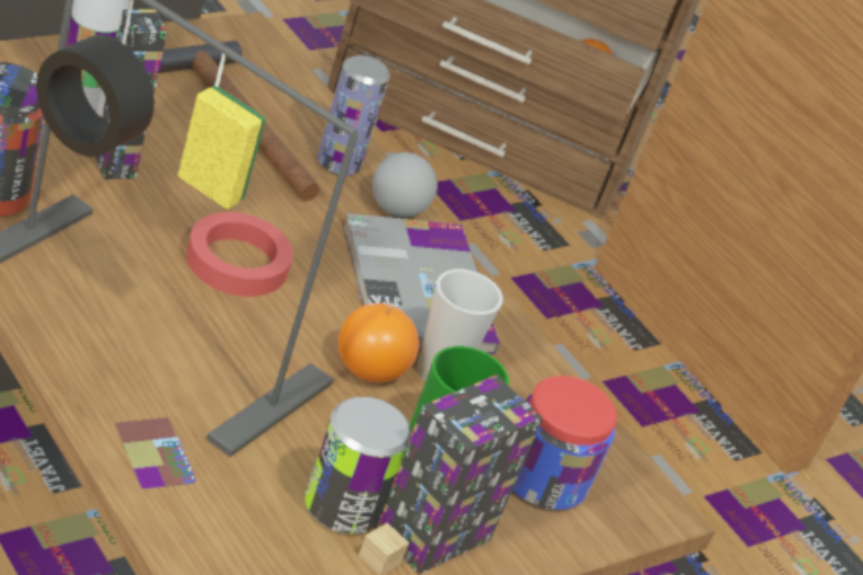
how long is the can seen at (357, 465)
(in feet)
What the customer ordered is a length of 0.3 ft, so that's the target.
Approximately 0.4 ft

